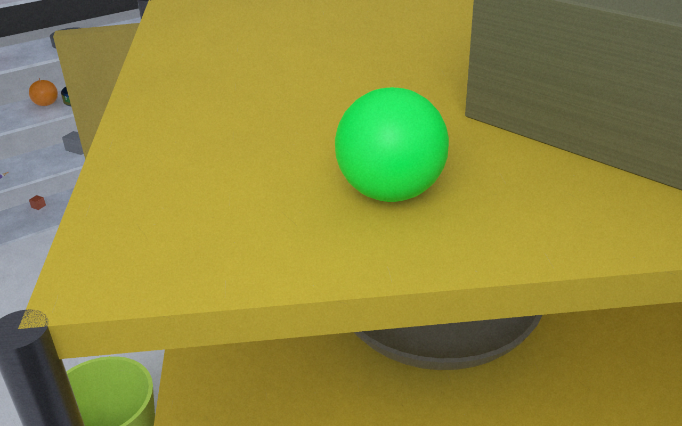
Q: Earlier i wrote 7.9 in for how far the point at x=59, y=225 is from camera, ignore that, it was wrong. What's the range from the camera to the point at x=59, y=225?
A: Its depth is about 9.9 in.
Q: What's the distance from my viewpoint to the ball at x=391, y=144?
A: About 9.1 in.
